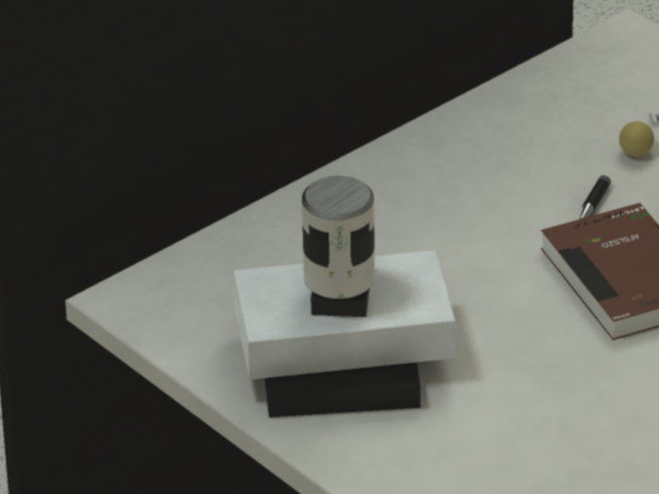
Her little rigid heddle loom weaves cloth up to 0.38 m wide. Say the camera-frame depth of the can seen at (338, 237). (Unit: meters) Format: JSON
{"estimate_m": 4.18}
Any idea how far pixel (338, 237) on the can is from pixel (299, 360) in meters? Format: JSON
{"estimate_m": 0.15}
